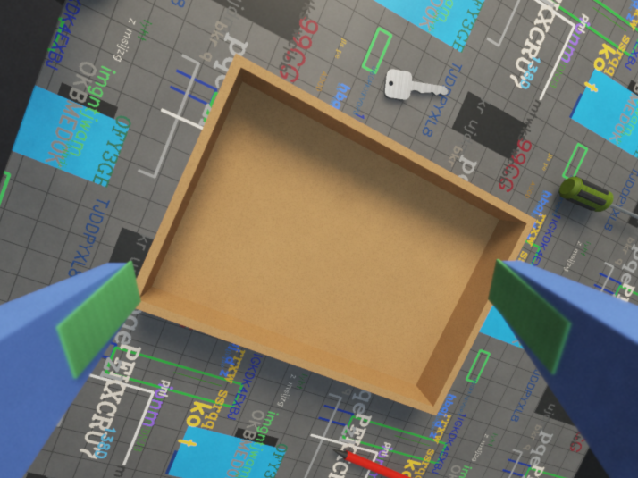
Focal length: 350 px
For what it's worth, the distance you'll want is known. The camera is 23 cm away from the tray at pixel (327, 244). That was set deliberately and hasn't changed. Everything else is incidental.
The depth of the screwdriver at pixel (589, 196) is 24 cm.
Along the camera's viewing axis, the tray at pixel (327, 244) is 23 cm out.
